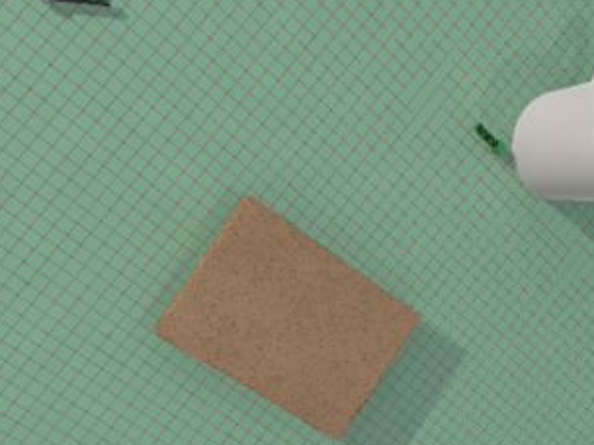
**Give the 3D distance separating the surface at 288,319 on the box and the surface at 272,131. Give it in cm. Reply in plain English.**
Just about 11 centimetres.

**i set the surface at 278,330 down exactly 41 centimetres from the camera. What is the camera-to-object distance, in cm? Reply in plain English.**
The camera is 41 centimetres from the surface at 278,330.

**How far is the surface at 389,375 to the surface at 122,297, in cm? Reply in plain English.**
I get 17 centimetres.

